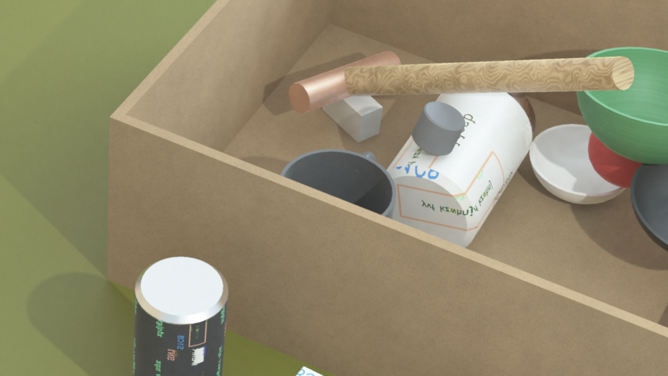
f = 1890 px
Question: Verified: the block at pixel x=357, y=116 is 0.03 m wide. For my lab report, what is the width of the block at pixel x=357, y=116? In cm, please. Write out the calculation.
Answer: Real span ≈ 3.0 cm (as stated)
No estimate is needed, so the answer is 3.0 cm.
